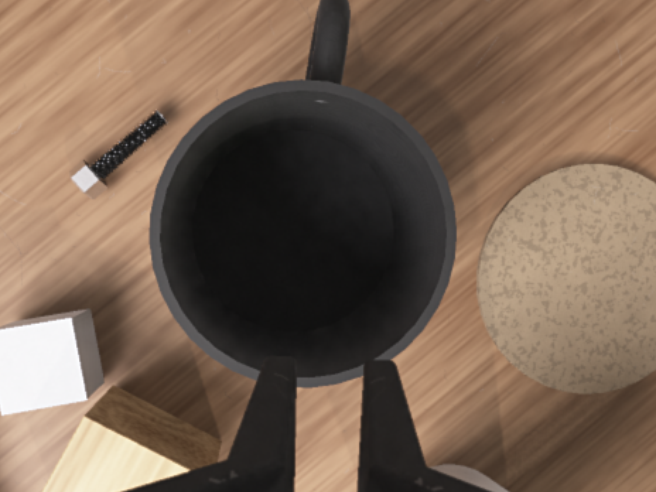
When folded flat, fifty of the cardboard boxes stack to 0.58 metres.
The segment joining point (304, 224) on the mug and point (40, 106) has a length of 0.114 metres.
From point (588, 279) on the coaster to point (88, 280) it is 0.208 metres.
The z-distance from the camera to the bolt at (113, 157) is 0.299 metres.
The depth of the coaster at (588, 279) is 0.321 metres.
